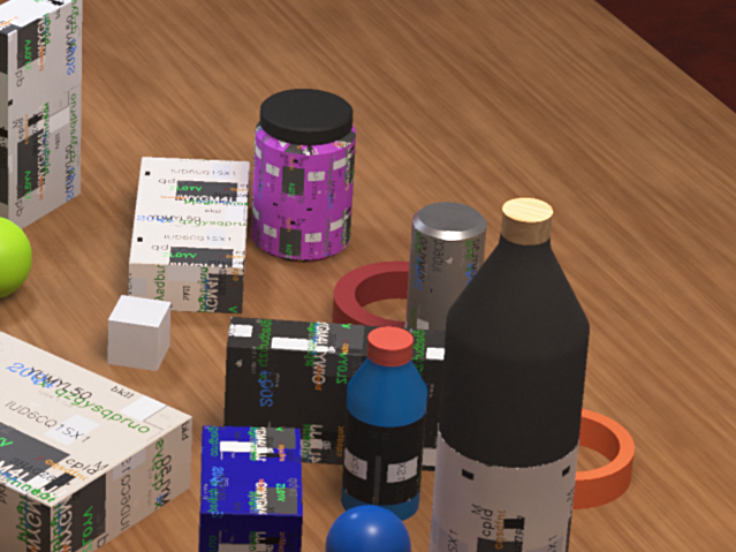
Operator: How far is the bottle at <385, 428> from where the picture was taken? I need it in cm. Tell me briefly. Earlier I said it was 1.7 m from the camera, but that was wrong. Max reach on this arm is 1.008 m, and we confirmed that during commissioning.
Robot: Estimated at 223 cm.
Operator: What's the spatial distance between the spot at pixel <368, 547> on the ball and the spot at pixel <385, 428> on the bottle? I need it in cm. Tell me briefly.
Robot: I'd say 10 cm.
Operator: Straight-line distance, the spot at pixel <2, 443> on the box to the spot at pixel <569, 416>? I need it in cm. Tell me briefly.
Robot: 41 cm
